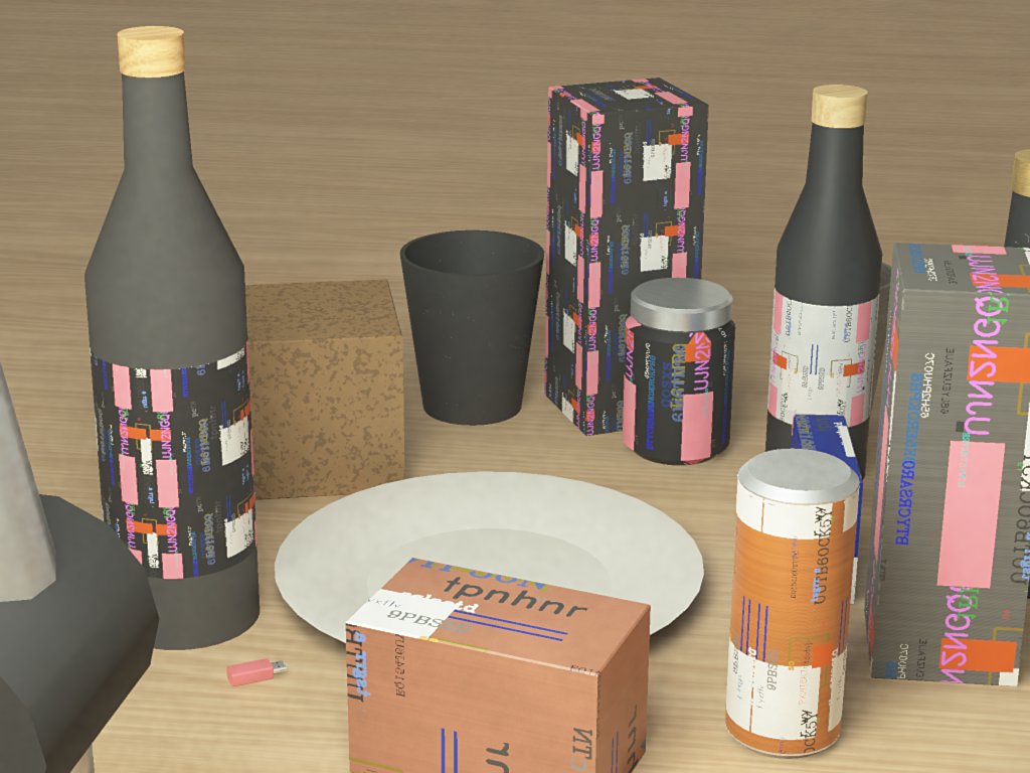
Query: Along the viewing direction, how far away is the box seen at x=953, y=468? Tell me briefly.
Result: The range from the camera to the box seen at x=953, y=468 is 95.2 cm.
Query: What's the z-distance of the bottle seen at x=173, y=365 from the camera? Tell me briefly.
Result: The range from the camera to the bottle seen at x=173, y=365 is 96.3 cm.
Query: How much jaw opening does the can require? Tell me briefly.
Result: The true width of the can is 5.2 cm.
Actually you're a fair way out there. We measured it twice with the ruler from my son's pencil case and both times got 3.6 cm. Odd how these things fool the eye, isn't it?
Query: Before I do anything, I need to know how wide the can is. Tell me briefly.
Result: The true width of the can is 3.6 cm.
